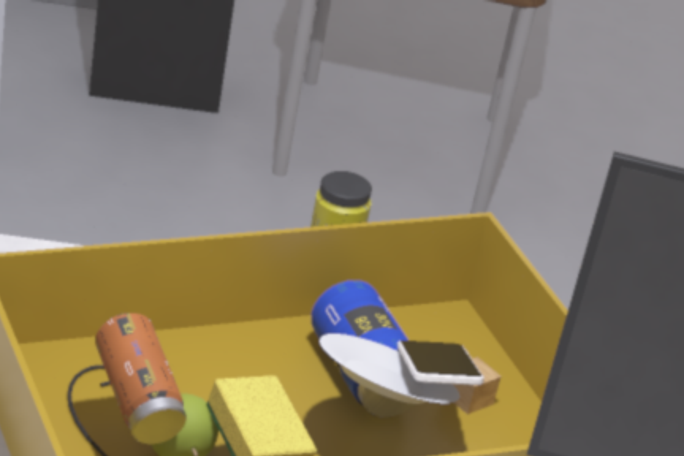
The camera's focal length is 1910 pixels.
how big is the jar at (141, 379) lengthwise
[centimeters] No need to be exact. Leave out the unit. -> 14
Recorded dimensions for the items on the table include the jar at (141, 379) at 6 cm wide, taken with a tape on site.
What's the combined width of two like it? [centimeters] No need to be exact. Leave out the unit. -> 12
